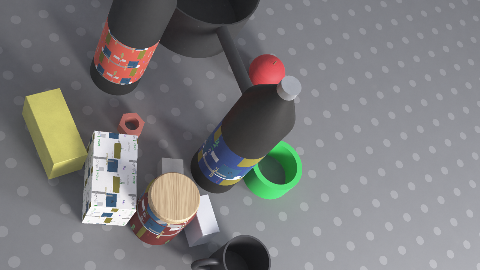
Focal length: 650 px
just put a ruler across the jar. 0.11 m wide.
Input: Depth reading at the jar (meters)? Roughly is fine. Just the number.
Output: 1.29
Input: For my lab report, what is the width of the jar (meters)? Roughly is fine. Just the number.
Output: 0.11
